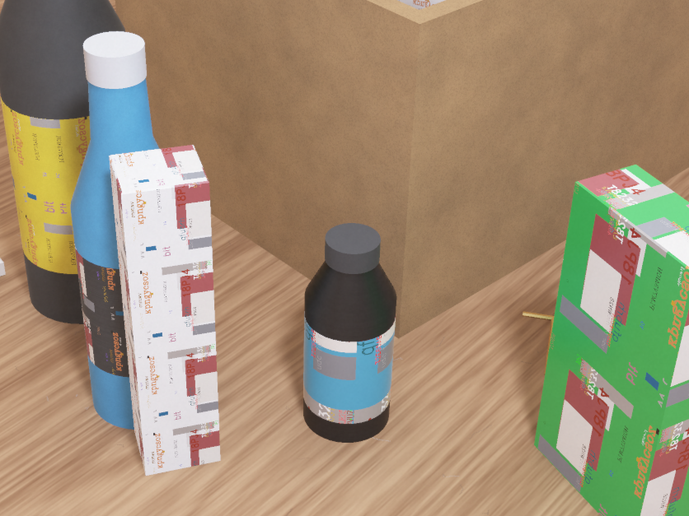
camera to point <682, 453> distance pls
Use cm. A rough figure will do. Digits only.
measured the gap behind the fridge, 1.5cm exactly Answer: 63
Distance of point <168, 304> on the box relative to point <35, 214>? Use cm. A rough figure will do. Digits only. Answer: 17
